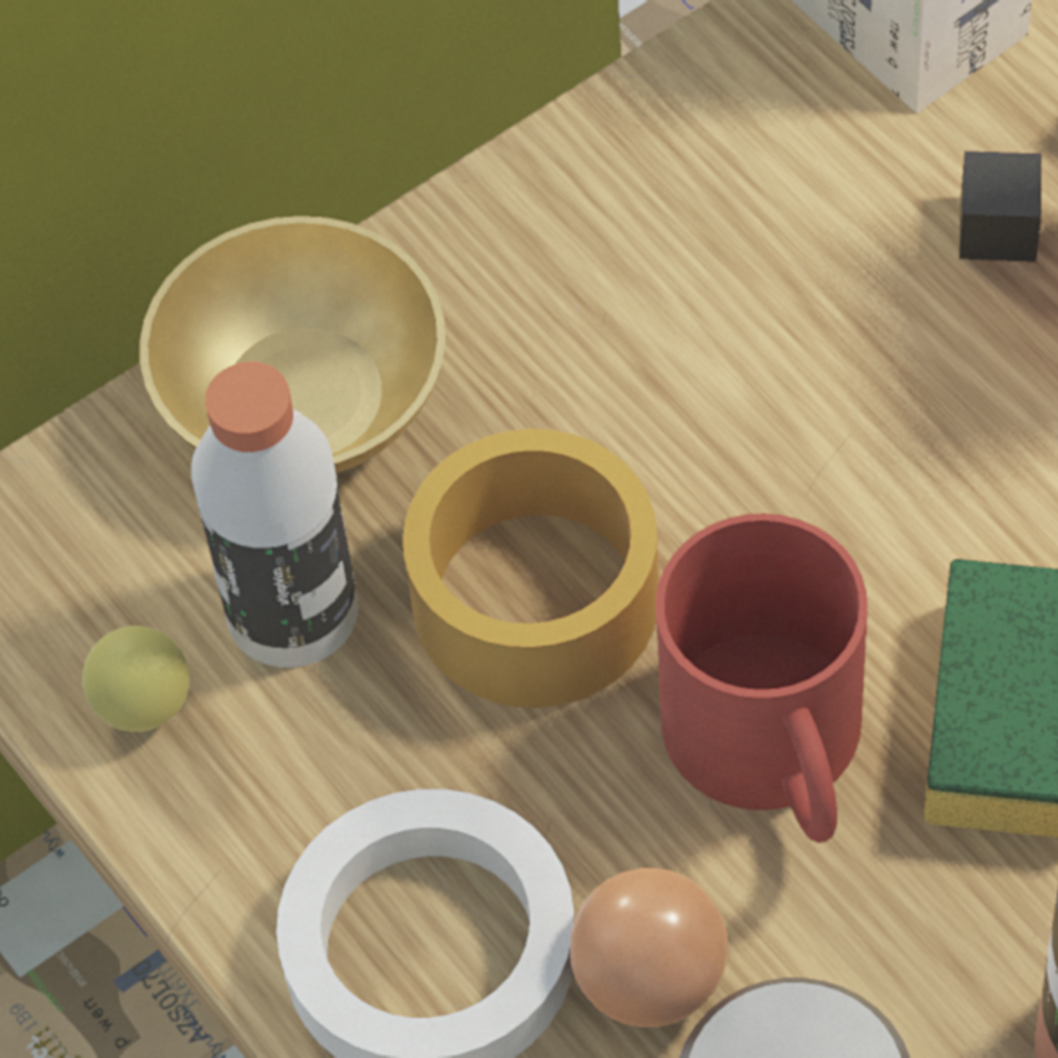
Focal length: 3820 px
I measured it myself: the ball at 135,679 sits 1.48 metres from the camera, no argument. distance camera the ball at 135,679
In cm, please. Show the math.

Depth ≈ 148.0 cm (from the question)
Answer: 148.0 cm
